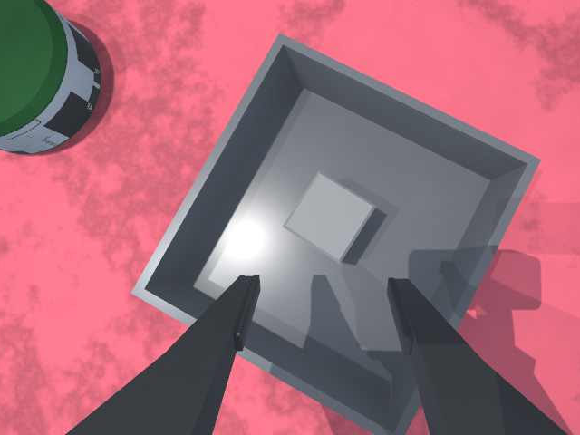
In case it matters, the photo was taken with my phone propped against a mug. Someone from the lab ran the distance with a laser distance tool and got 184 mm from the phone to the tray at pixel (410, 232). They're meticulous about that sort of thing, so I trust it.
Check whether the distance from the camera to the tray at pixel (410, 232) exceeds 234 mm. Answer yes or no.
no
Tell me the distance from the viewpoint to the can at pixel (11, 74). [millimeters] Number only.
185
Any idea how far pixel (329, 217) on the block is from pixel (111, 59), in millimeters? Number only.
169
